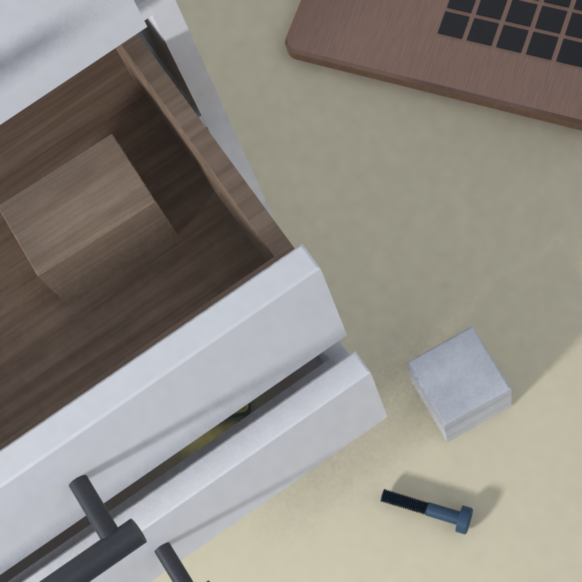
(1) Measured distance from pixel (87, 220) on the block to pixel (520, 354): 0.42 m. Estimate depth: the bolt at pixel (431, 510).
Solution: 0.953 m
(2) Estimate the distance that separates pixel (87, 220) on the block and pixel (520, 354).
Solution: 0.42 m
